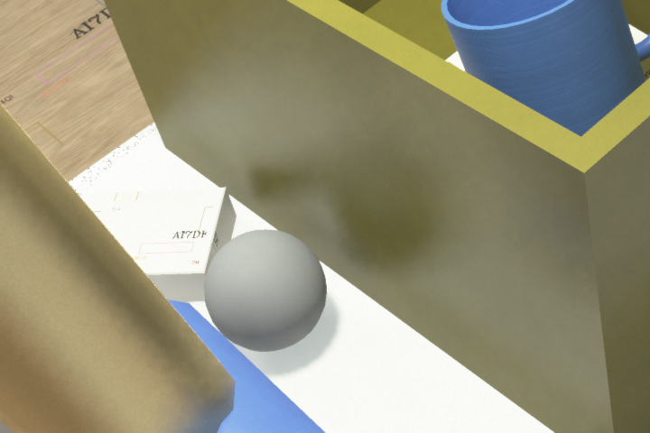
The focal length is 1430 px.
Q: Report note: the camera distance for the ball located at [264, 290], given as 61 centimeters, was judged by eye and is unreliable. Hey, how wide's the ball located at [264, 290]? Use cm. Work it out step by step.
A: Distance from the camera: about 76.8 cm
Edge pixels: (204, 290), (326, 290)
Apparent size = 326 - 204 = 122 px
Physical size = distance from the camera * apparent size / focal length = 76.8 * 122 / 1430 = 6.6 cm
